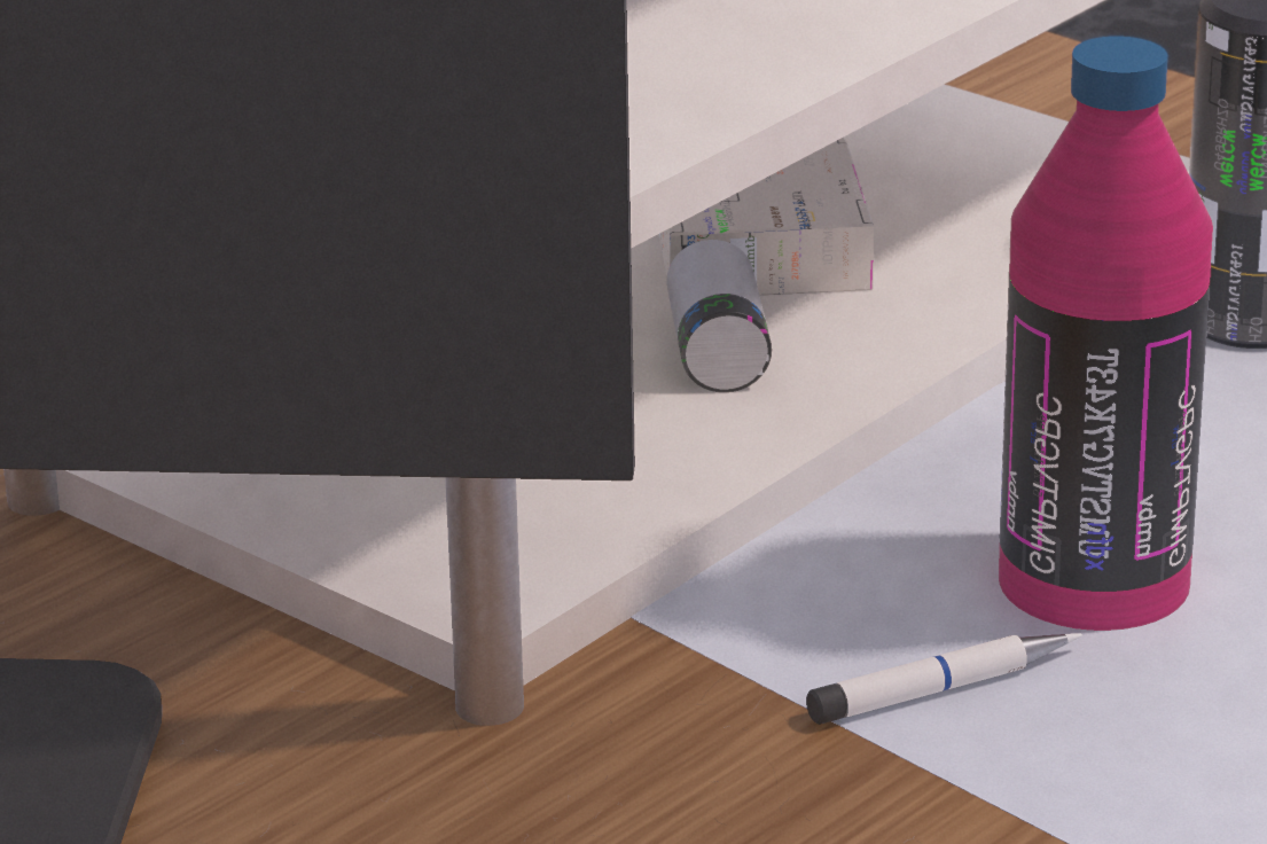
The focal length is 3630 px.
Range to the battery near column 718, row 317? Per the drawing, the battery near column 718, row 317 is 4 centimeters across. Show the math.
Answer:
Actual span ≈ 4.0 cm (as stated)
Edges: (675, 326), (761, 305)
Span in the image = √((761 - 675)² + (326 - 305)²) = 89 px
Depth = focal length × actual span / span in the image = 3630 × 4.0 / 89 = 163.1 cm
